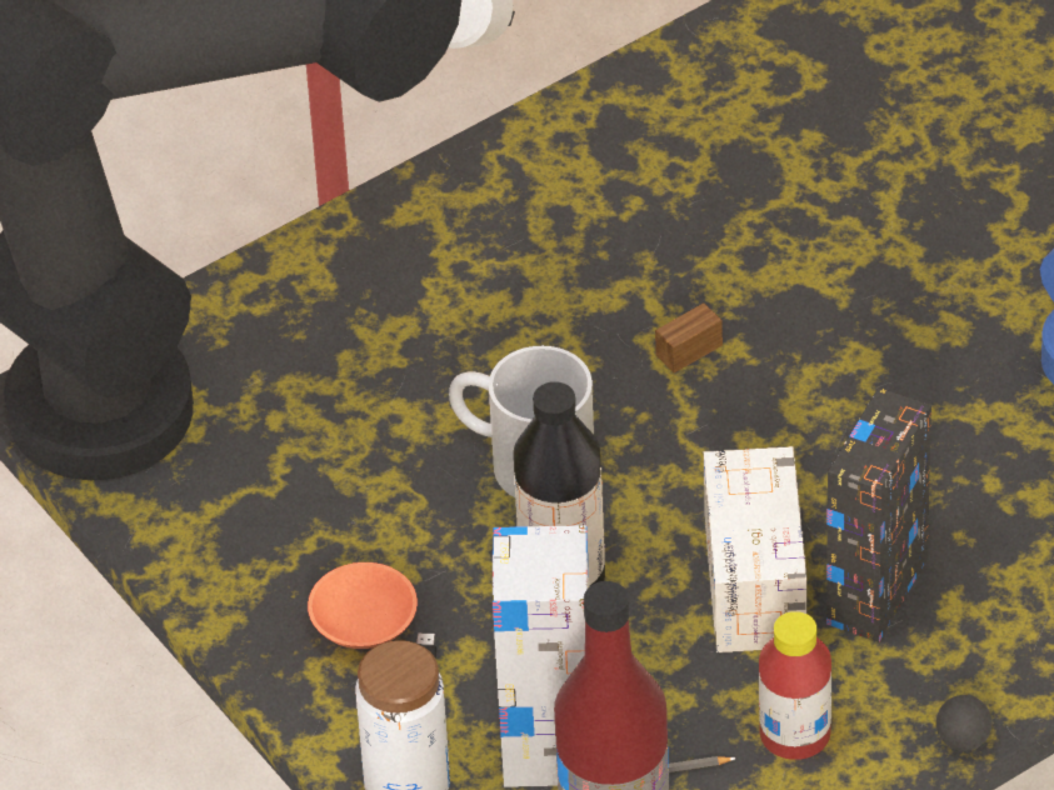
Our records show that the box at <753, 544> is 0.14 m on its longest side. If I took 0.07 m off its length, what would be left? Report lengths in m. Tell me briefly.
That comes to 0.07 m.
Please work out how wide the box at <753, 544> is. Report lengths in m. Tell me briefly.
0.07 m
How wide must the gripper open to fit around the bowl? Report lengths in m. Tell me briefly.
0.08 m wide.
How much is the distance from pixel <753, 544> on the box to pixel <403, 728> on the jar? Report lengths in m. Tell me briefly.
0.3 m
